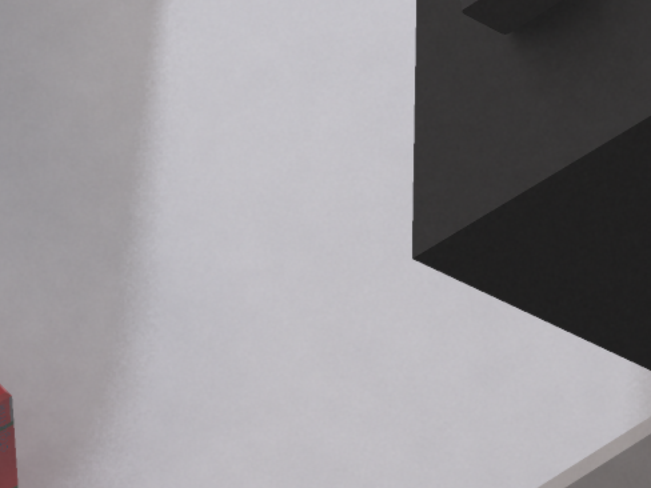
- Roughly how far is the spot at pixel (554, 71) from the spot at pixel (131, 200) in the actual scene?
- around 29.2 cm
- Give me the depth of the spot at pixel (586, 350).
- around 103.2 cm
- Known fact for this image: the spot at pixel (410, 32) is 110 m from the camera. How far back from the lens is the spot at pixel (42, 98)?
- around 108.7 cm
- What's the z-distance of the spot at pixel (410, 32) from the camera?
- That 110 m doesn't fit this picture. I'd estimate 110 cm.
